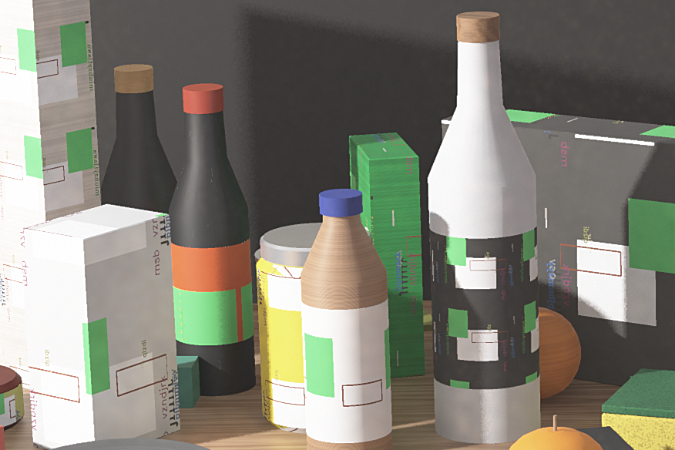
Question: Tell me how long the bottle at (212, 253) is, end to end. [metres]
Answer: Around 0.24 m.

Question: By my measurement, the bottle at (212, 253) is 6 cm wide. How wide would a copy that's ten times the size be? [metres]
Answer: 0.6 m.

